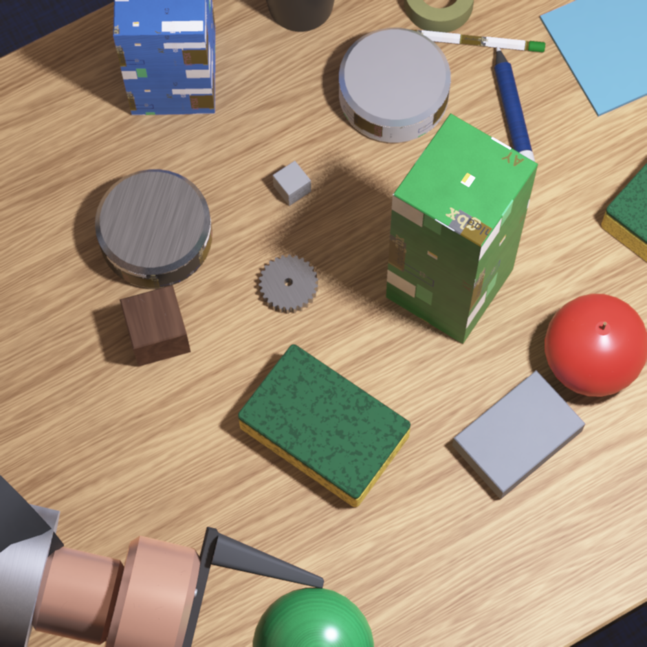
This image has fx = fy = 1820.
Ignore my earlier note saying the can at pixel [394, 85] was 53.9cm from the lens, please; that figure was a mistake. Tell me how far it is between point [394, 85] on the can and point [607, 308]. 24.4cm
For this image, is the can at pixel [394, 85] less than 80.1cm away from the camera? nope
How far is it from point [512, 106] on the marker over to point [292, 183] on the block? 18.1cm
